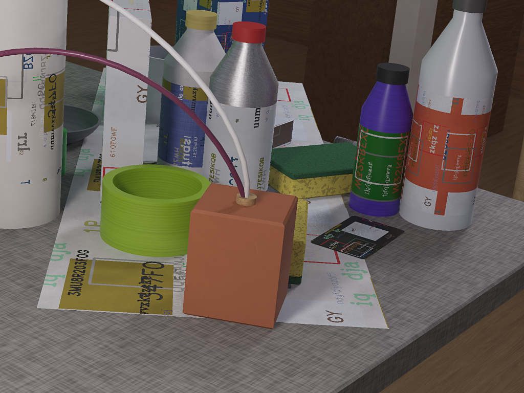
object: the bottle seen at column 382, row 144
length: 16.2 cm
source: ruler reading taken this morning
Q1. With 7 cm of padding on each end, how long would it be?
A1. Going by the figure you gave, it's 30.2 cm.

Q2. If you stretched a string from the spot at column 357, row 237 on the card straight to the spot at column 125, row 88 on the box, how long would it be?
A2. It comes to 27.6 cm.

